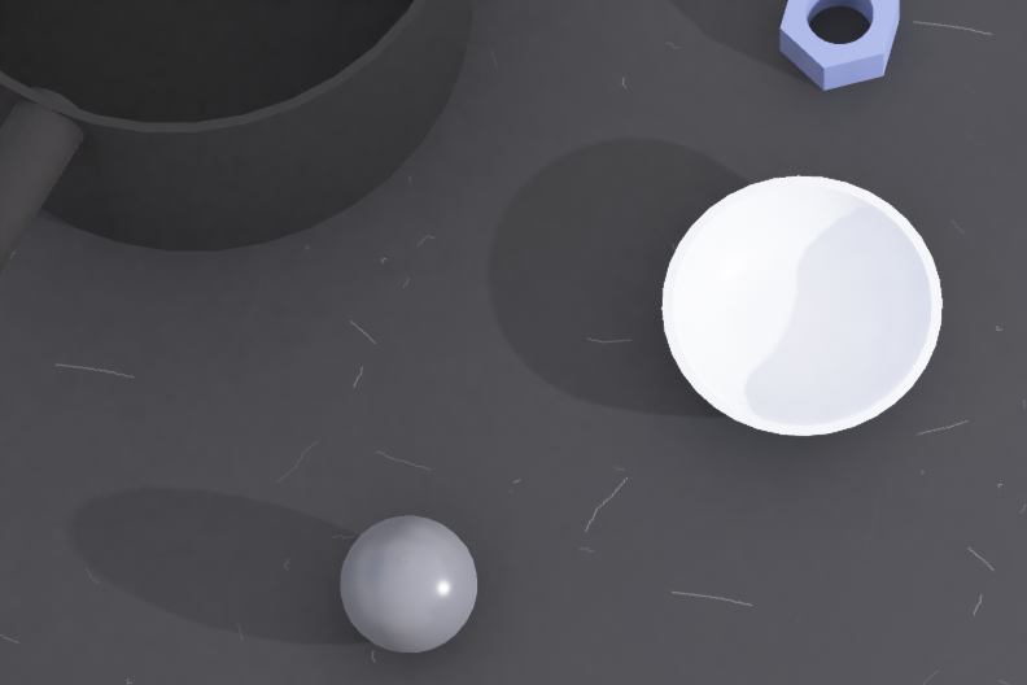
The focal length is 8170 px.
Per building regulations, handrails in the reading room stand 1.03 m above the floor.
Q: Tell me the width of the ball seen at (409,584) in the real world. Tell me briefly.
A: 0.04 m wide.
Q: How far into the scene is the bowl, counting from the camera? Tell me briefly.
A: Around 2.43 m.
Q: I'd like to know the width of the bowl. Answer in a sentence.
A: I'd say 0.08 m.
